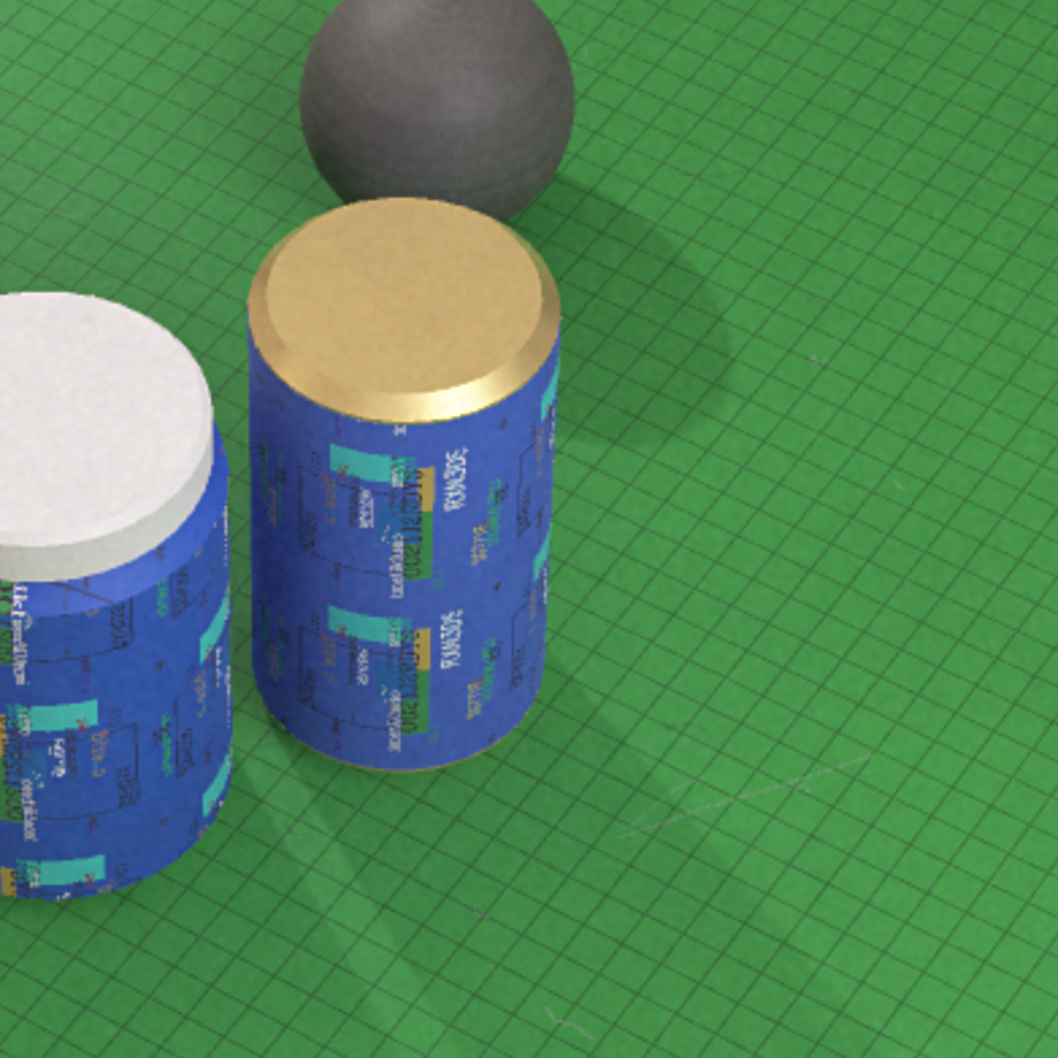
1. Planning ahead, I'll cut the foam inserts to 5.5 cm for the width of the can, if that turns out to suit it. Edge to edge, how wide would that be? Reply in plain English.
roughly 6.4 cm
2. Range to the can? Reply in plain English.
About 113.5 cm from the camera.
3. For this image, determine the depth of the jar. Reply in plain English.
Maybe 111.1 cm.
